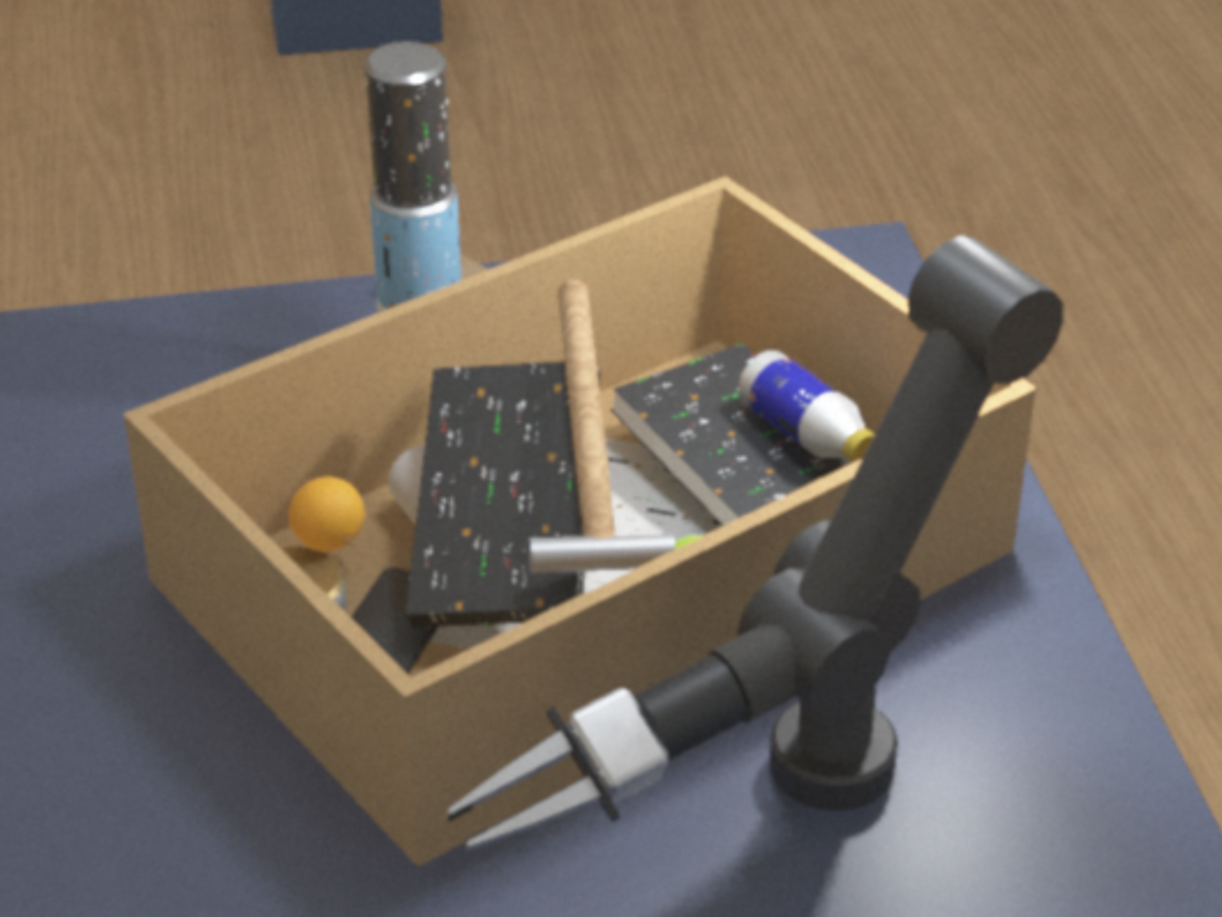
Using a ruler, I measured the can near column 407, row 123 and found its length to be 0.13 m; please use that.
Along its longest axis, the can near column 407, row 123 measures 0.13 m.
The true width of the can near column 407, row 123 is 0.06 m.
